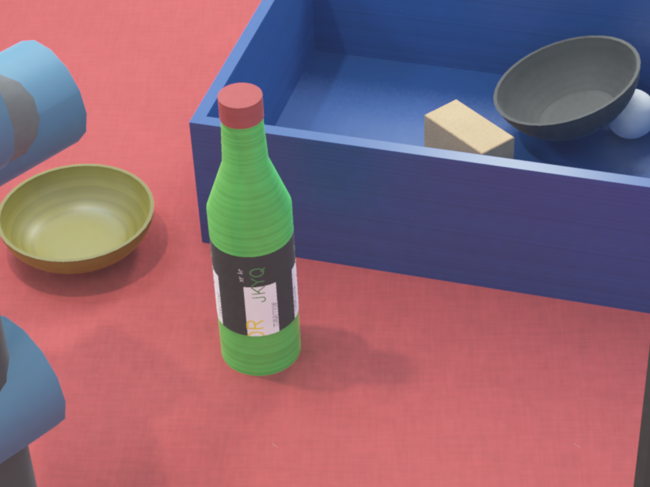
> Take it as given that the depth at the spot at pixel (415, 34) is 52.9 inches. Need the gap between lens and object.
52.9 inches.
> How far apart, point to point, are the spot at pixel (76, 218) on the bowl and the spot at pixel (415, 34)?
Approx. 12.5 inches.
